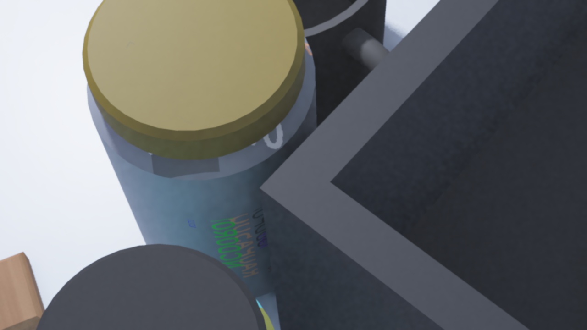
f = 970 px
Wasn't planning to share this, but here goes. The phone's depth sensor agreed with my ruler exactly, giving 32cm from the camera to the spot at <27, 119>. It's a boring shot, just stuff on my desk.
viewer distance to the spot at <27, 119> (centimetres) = 32
